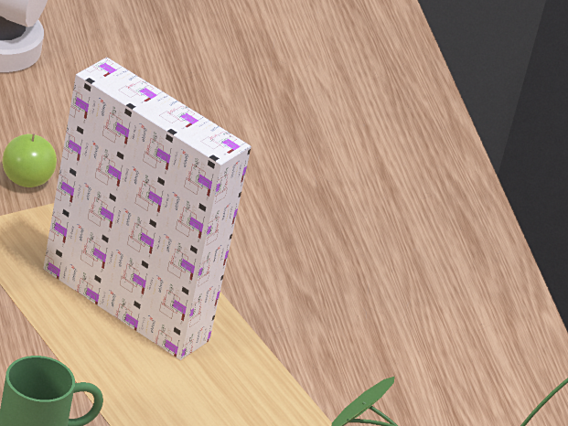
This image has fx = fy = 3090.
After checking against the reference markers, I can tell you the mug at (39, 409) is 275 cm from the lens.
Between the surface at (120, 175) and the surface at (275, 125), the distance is 41 cm.
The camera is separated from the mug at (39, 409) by 275 cm.
